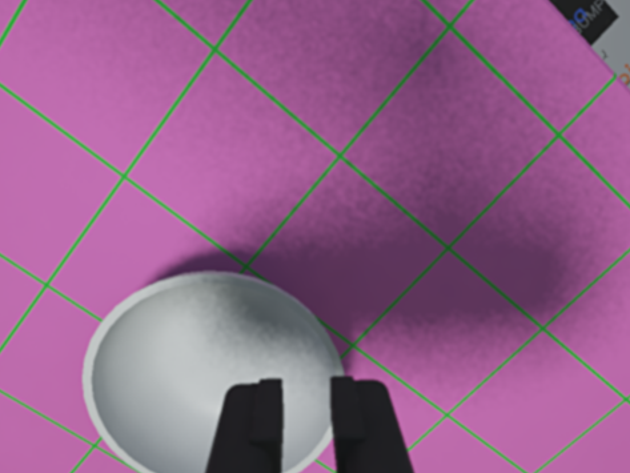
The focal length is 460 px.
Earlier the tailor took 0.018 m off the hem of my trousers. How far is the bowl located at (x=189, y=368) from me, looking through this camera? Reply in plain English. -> The depth is 0.189 m.
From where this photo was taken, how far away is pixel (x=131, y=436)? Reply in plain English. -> Around 0.176 m.
